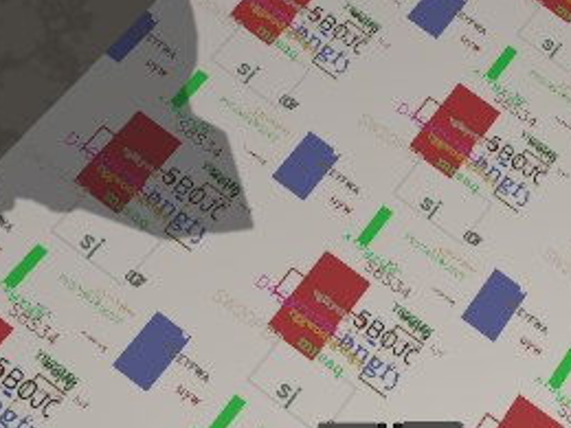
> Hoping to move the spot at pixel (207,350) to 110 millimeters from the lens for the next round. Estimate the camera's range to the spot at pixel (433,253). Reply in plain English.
178 millimeters from the camera.
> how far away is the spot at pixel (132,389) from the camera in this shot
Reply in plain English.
Roughly 168 millimeters from the viewpoint.
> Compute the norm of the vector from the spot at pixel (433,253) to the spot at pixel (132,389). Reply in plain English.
About 80 millimeters.
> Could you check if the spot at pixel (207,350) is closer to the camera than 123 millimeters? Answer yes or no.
No
